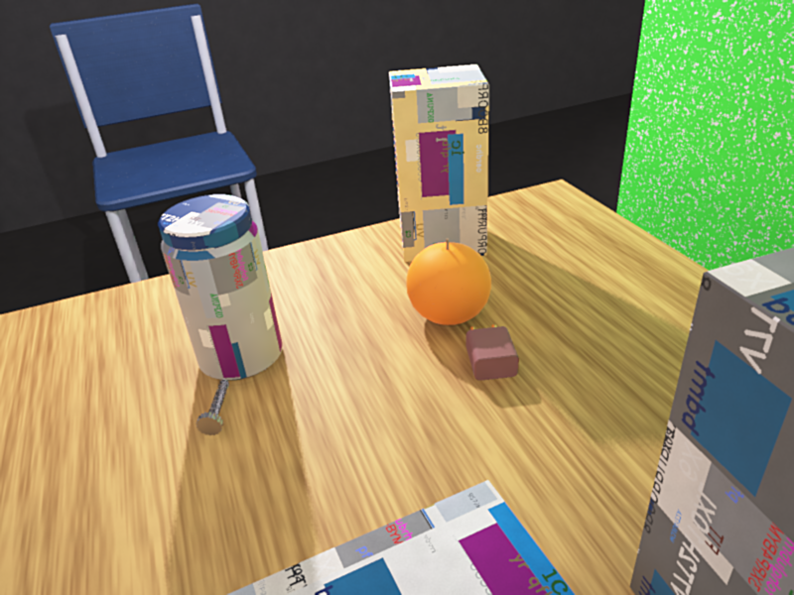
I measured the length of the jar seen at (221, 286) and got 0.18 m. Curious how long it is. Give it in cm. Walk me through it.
True span = 18.0 cm (as stated)
So the length is 18.0 cm.
